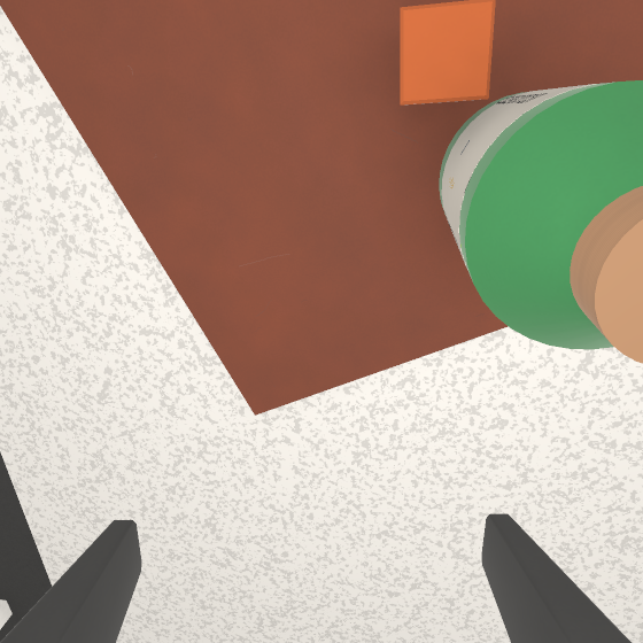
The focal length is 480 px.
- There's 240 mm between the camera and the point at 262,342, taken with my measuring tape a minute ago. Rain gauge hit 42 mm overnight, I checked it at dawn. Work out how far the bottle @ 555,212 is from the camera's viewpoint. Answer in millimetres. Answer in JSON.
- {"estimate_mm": 95}
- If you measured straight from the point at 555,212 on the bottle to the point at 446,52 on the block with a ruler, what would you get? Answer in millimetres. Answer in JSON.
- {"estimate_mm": 76}
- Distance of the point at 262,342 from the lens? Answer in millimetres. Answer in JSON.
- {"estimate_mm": 240}
